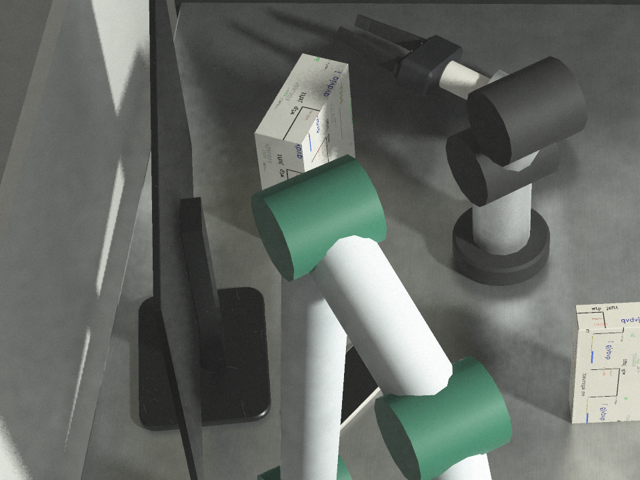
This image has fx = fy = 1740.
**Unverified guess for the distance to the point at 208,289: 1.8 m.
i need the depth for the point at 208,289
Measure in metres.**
2.1 m

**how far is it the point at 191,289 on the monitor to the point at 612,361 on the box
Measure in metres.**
0.5 m

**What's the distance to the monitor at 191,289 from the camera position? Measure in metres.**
2.2 m

